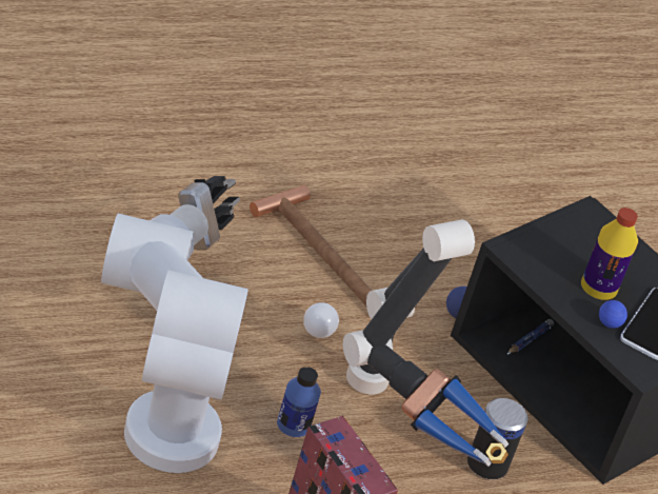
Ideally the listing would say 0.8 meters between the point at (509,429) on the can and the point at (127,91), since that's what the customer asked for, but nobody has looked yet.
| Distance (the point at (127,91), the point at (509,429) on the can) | 1 meter |
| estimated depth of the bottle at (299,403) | 3.2 meters |
